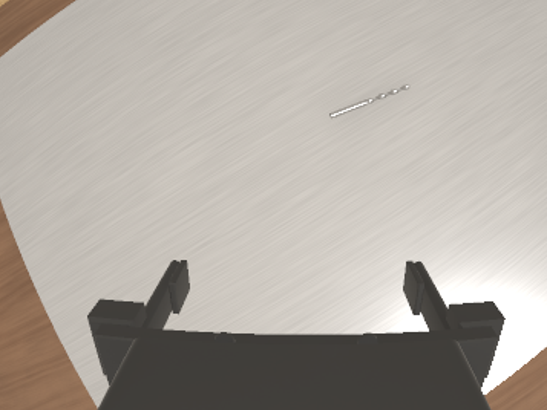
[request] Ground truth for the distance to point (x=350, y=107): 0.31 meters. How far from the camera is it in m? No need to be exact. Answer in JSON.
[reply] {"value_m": 0.31}
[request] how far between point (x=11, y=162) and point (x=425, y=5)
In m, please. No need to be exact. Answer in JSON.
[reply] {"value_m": 0.39}
